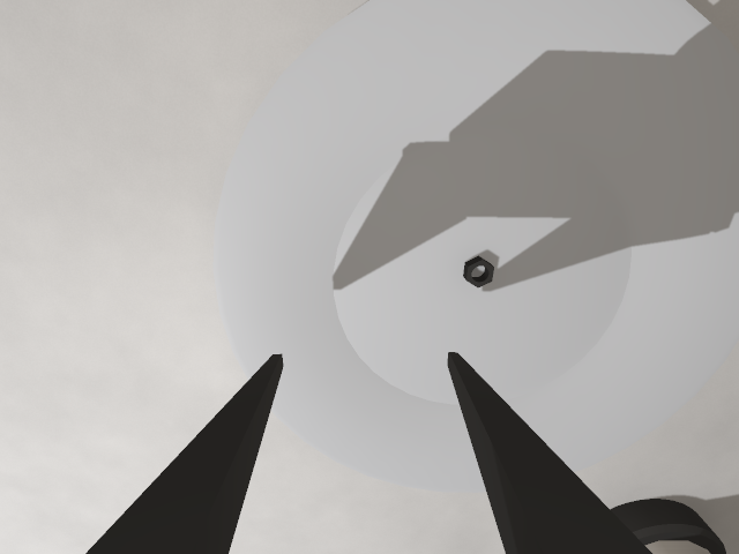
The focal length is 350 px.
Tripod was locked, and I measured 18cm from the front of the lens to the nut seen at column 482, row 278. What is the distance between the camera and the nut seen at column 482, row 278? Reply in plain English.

That's given as 18cm.

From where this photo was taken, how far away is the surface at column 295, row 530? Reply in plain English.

The camera is 26cm from the surface at column 295, row 530.

